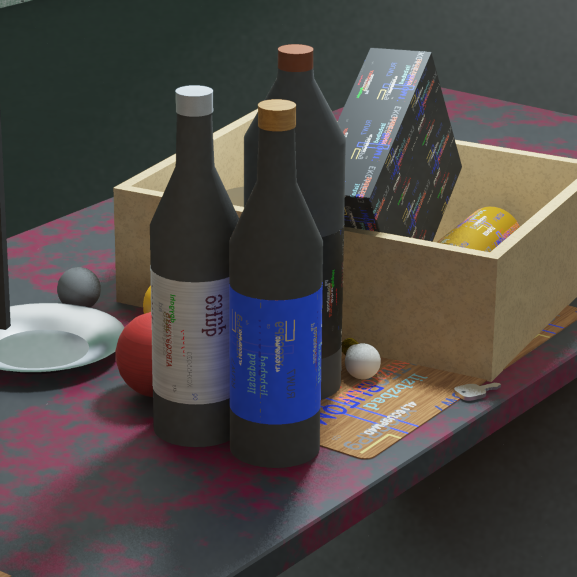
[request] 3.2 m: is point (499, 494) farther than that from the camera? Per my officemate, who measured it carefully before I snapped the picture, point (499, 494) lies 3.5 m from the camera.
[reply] yes
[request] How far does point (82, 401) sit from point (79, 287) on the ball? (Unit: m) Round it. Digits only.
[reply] 0.2
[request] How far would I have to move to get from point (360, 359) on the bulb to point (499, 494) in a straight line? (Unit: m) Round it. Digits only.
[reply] 1.5
